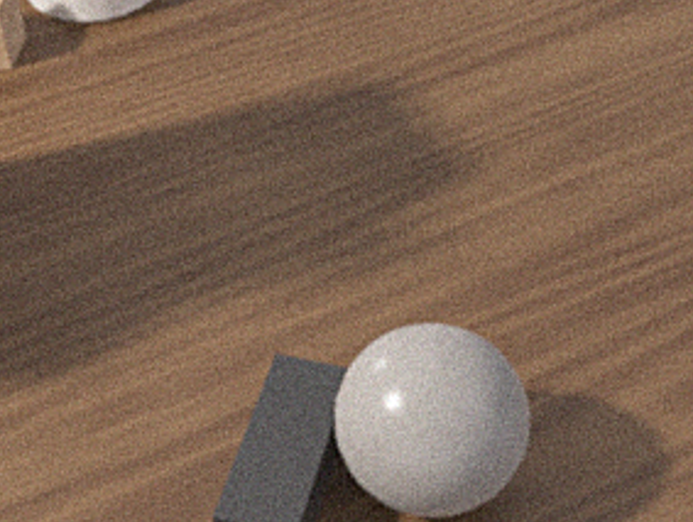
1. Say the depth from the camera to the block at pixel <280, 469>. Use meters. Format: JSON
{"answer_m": 0.46}
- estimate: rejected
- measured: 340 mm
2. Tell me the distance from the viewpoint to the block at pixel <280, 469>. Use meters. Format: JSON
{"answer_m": 0.34}
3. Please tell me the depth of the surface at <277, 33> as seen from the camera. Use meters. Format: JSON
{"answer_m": 0.503}
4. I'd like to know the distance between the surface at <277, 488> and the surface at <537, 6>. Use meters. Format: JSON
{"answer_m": 0.25}
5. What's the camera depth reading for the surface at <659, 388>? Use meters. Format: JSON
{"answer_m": 0.386}
